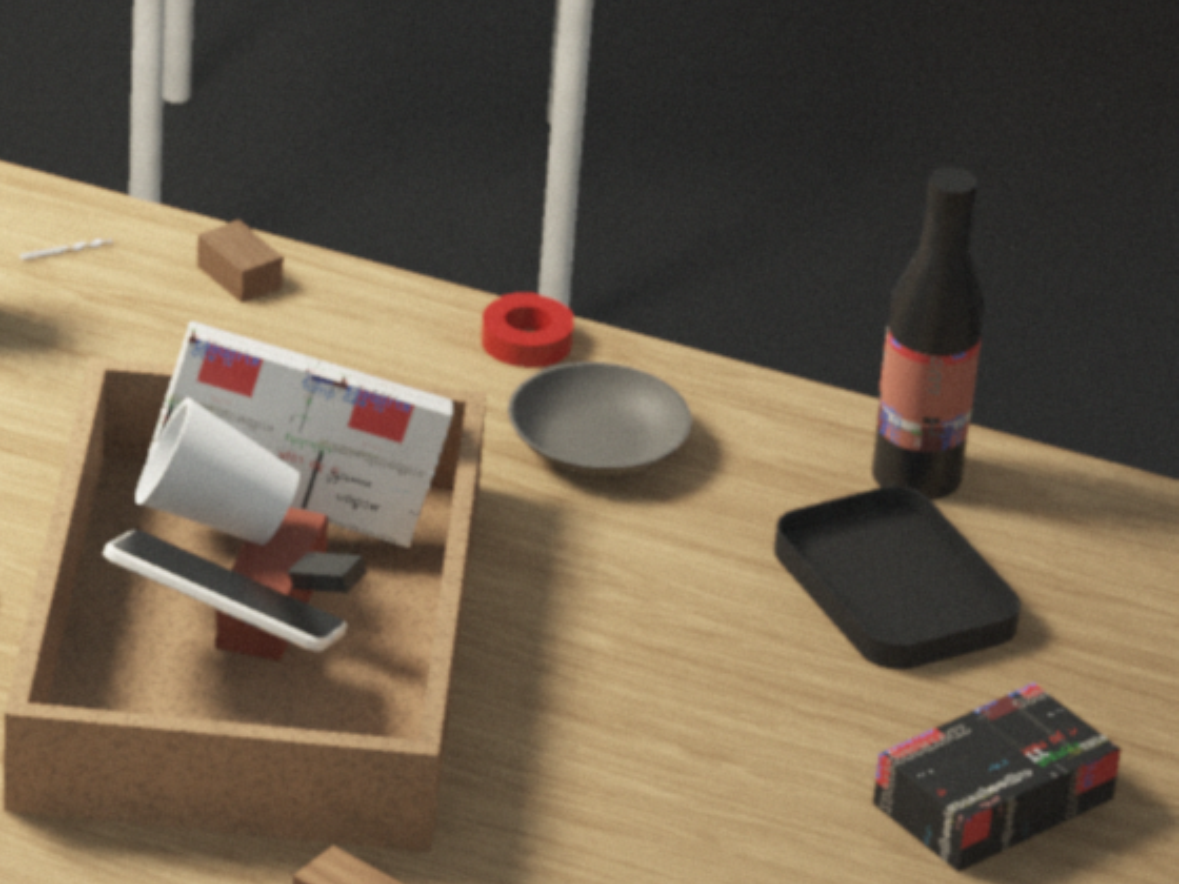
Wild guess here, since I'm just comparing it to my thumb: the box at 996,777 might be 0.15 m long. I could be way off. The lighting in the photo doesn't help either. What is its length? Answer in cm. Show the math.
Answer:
Distance ≈ 337.1 cm
Edge pixels: (898, 822), (1096, 728)
Span in pixels = √((1096 - 898)² + (822 - 728)²) = 219 px
Focal length ≈ 5560 px
True span = distance × span in pixels / focal length = 337.1 × 219 / 5560 = 13.3 cm
